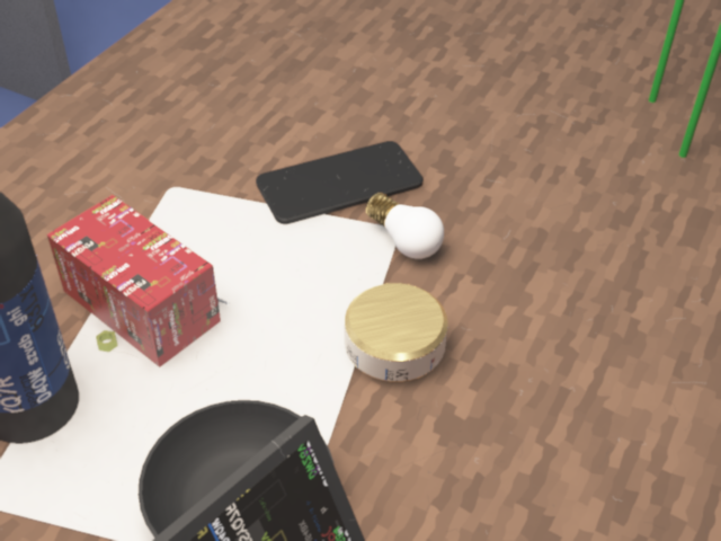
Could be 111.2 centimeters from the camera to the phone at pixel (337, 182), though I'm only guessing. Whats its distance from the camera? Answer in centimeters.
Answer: Around 94.5 centimeters
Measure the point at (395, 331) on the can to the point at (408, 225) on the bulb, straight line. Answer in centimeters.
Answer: Around 12 centimeters
